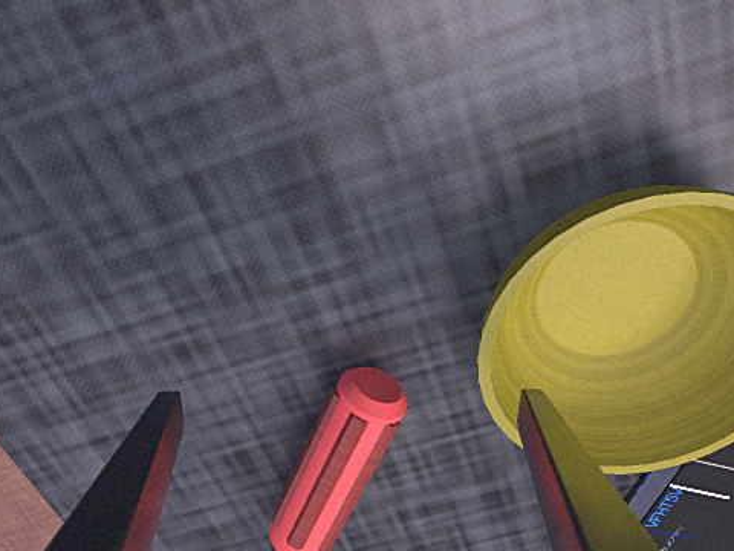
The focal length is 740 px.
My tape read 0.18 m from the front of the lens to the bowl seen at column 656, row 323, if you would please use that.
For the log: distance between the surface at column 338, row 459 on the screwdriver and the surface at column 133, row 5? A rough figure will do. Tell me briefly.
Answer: Straight line: 0.11 m.
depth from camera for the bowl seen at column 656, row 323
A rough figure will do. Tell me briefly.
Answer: 0.18 m, going by the figure you gave.
